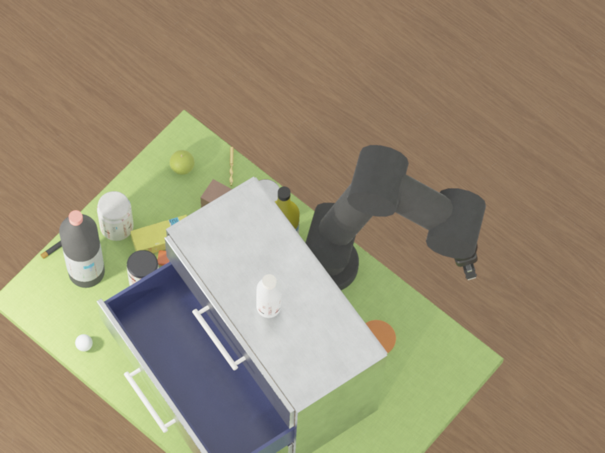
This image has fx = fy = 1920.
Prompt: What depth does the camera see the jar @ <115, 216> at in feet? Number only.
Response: 14.8

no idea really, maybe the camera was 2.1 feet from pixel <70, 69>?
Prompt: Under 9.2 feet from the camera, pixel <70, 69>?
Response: no

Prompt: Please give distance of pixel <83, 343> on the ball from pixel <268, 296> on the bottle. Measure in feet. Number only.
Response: 2

